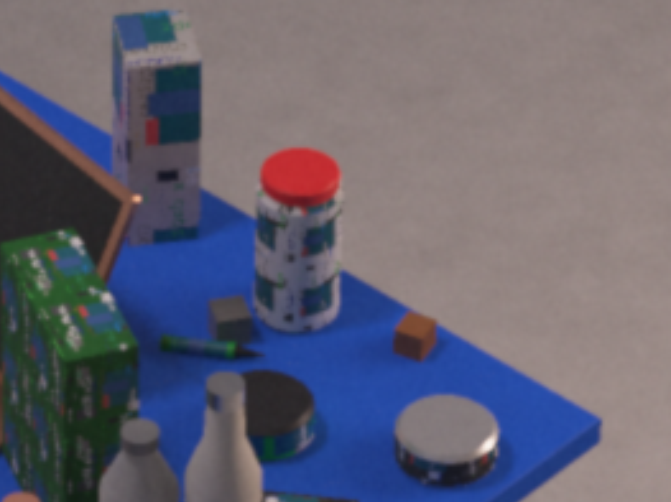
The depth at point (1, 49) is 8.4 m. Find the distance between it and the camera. 8.4 m.
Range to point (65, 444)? 5.56 m.
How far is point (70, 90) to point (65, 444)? 2.8 m.
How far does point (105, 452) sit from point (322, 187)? 0.49 m.
